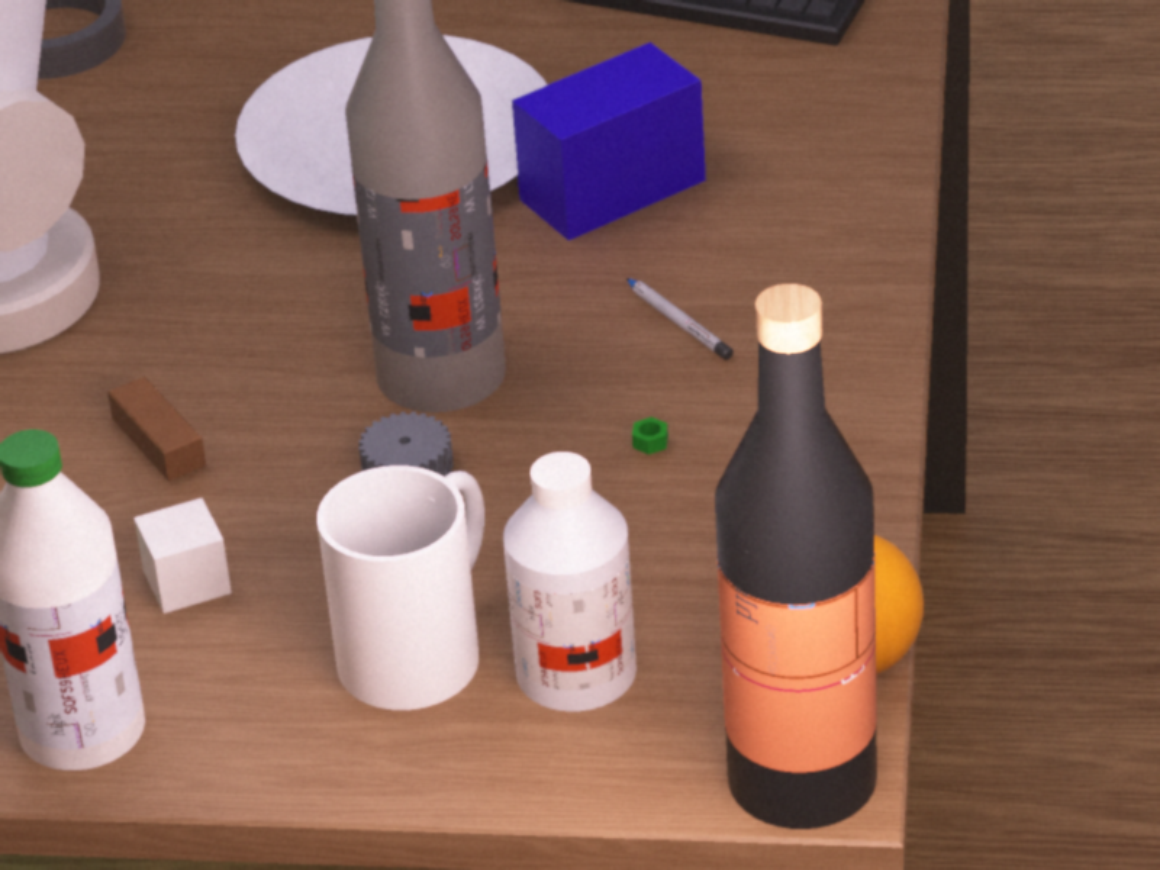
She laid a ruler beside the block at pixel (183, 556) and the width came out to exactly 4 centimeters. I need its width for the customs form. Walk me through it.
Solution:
True size = 4.0 cm (your figure)
So the width is 4.0 cm.
